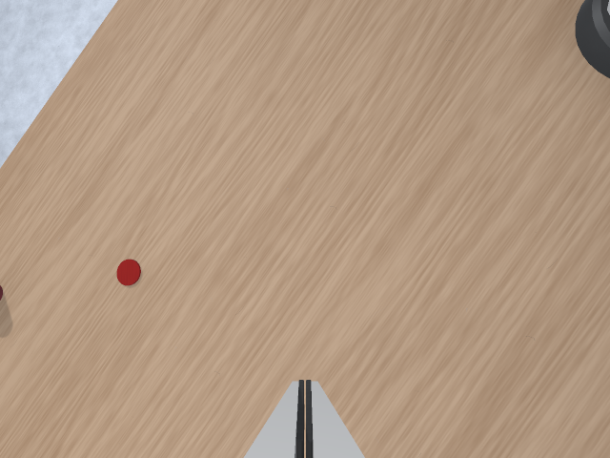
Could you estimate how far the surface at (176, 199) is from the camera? 261 millimeters.
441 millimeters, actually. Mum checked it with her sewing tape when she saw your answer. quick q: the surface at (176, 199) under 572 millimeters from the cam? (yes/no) Yes.
